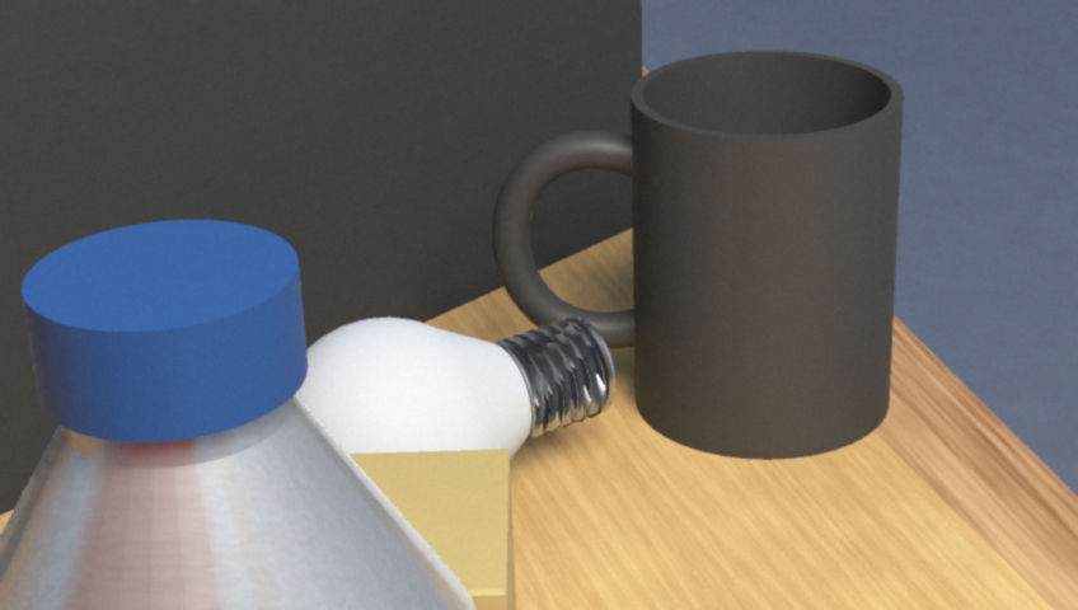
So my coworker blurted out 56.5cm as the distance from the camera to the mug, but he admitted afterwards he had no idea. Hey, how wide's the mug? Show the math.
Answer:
Distance ≈ 50.9 cm
Edge pixels: (492, 242), (895, 261)
Span in pixels = √((895 - 492)² + (261 - 242)²) = 403 px
Focal length ≈ 1990 px
Real span = distance × span in pixels / focal length = 50.9 × 403 / 1990 = 10.3 cm
